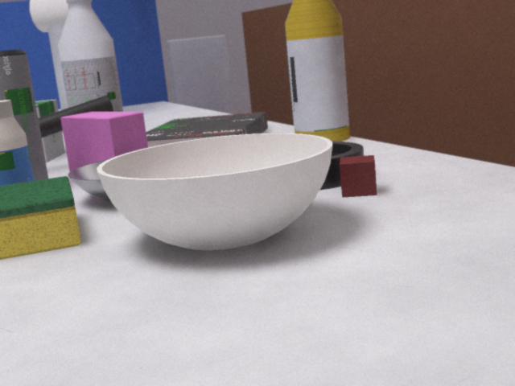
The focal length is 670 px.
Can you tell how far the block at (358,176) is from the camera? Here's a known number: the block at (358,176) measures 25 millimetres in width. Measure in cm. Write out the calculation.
Actual size = 2.5 cm (from the question)
Endpoints: (340, 177), (375, 175)
Size in the image = √((375 - 340)² + (177 - 175)²) = 35 px
Depth = focal length × actual size / size in the image = 670 × 2.5 / 35 = 47.9 cm
